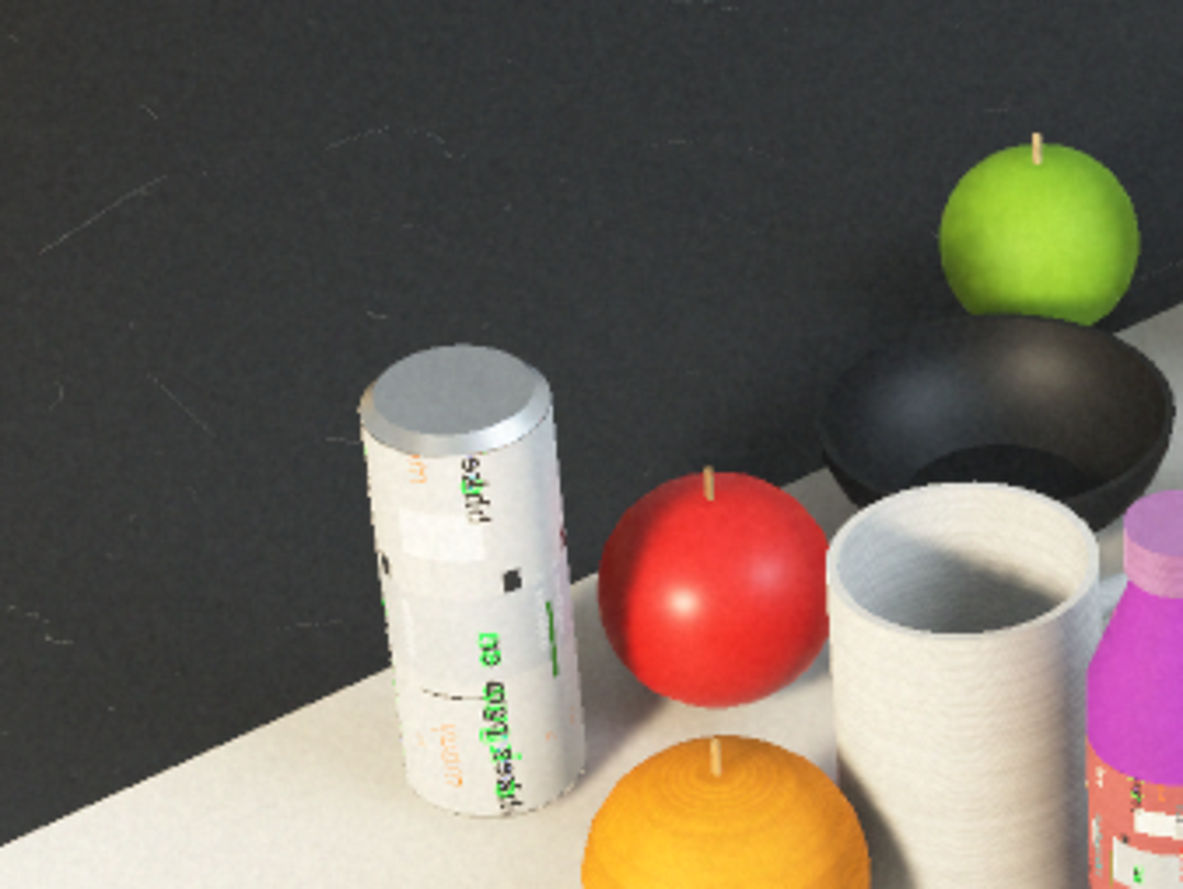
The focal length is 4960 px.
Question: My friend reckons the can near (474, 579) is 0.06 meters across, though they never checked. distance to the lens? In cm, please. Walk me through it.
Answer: Physical size ≈ 5.2 cm
Opposite edges: (381, 592), (566, 573)
Size in the image = √((566 − 381)² + (592 − 573)²) = 186 px
Distance from the camera = focal length × physical size ÷ size in the image = 4960 × 5.2 ÷ 186 = 138.7 cm
